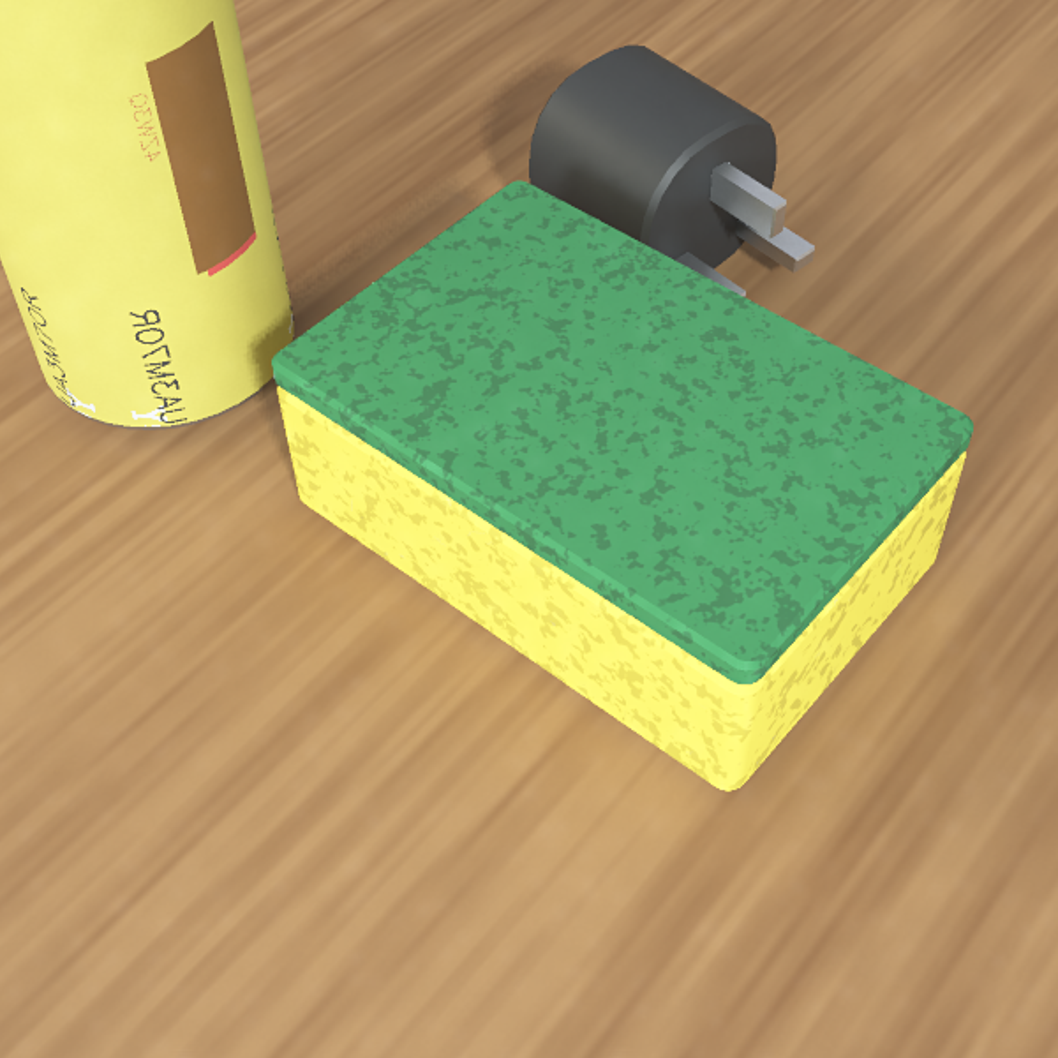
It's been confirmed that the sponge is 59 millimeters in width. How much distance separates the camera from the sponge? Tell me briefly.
The camera is 196 millimeters from the sponge.
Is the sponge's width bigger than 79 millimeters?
No
